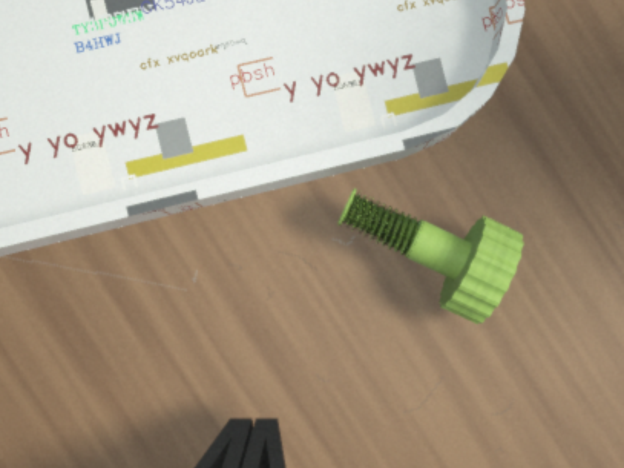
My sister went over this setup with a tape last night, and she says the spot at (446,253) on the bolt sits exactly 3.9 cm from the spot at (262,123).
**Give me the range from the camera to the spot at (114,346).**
Roughly 11.5 cm.

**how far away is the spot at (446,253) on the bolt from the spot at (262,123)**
3.9 cm.

